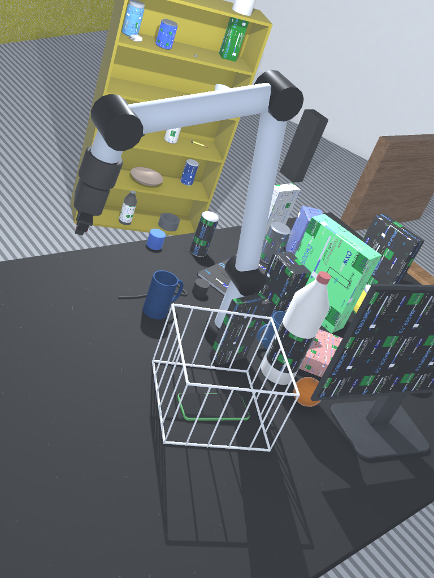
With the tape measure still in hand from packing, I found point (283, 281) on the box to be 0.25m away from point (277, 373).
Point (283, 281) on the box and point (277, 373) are 0.25m apart.
